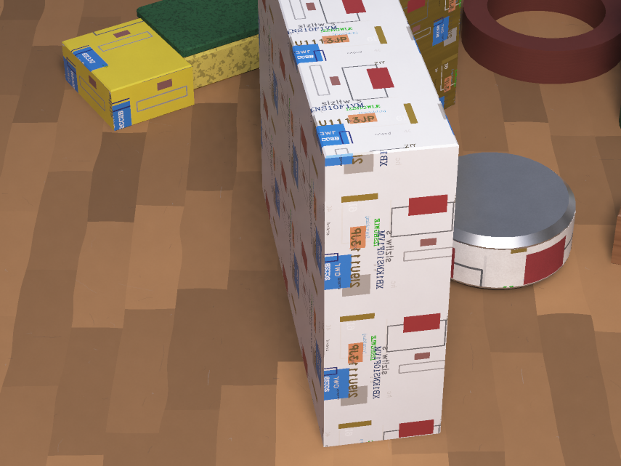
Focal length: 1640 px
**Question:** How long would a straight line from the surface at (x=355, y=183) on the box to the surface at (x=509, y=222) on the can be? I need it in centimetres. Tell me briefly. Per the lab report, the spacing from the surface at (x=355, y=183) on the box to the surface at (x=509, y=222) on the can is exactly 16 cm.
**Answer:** Straight line: 16 centimetres.

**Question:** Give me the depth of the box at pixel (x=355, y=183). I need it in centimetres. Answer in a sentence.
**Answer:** The depth is 56.4 centimetres.

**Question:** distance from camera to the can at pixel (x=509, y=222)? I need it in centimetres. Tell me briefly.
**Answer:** Depth: 70.7 centimetres.

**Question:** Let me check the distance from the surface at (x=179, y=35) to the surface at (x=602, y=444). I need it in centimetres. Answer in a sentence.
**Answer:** I get 32.4 centimetres.

